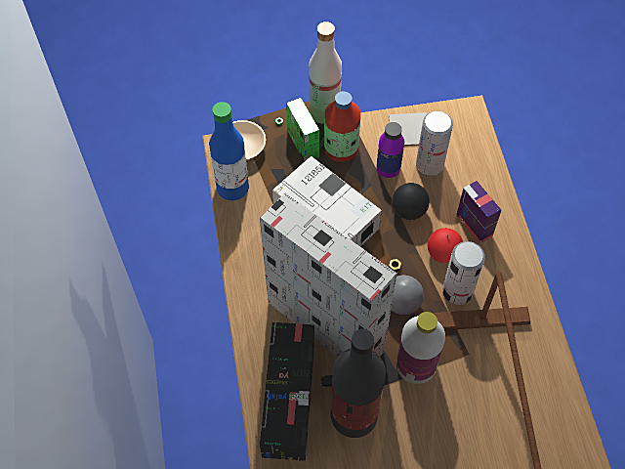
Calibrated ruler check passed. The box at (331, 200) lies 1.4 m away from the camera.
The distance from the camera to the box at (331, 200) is 1.4 m.
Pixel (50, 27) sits 2.73 m from the camera.
